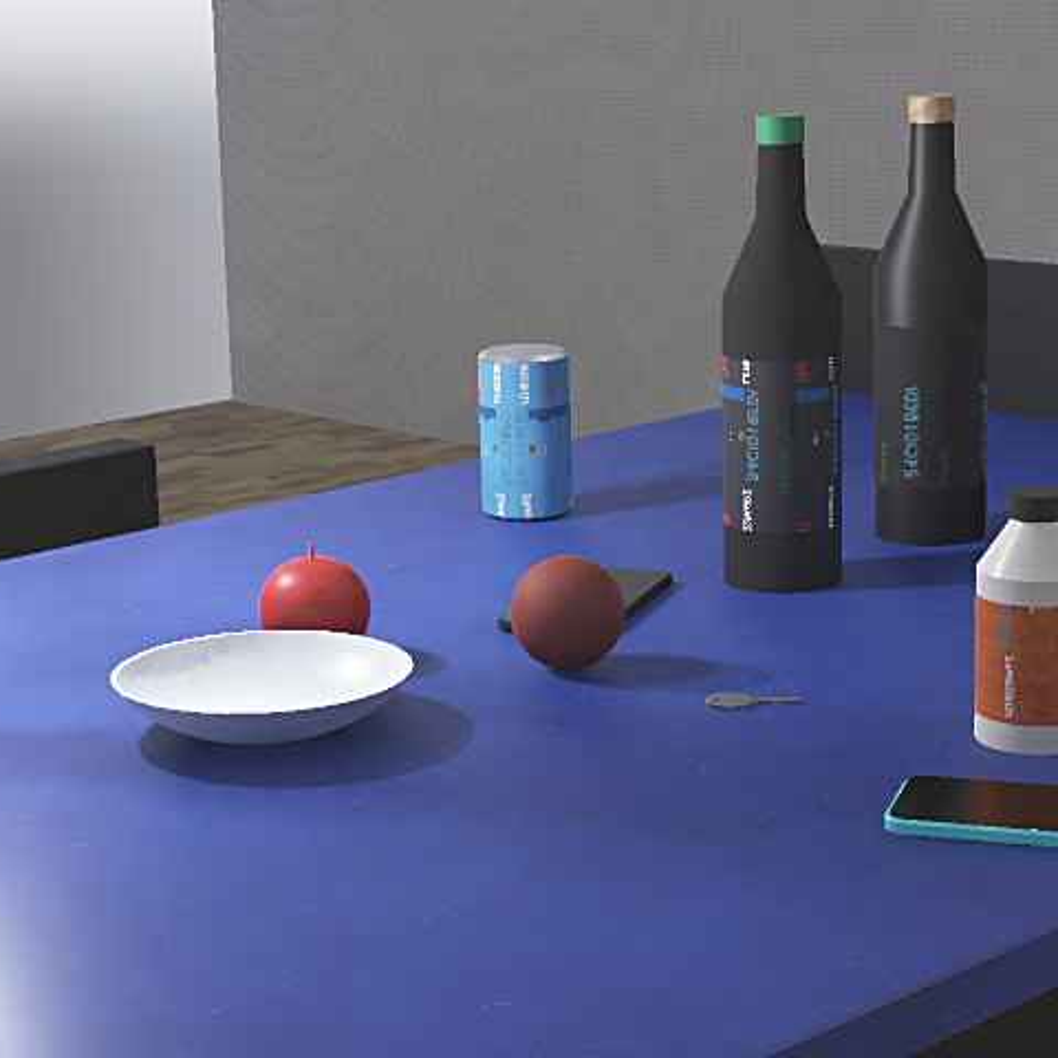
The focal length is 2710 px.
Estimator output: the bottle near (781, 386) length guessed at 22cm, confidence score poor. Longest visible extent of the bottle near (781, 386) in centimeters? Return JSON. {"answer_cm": 30}
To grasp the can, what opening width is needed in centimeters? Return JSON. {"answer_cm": 6}
